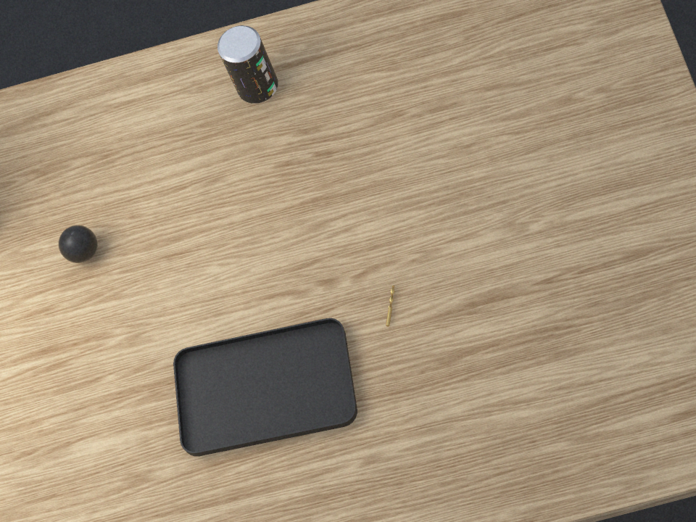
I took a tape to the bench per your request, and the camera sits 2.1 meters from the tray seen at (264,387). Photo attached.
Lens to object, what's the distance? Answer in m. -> 2.1
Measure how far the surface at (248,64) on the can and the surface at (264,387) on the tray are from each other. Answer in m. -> 0.57
